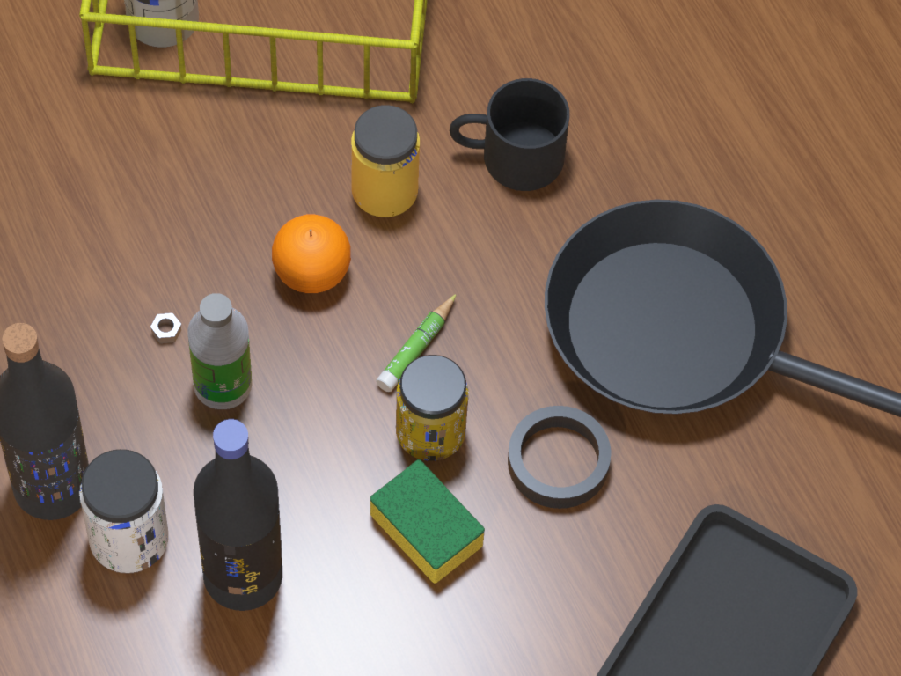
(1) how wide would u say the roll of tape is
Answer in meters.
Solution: About 0.1 m
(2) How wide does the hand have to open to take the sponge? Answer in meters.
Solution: About 0.07 m
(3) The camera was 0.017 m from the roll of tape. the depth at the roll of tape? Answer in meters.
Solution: I think there's been a mix-up: it looks like 2.79 m, not 0.017 m.
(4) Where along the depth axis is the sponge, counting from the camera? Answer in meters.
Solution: About 2.71 m
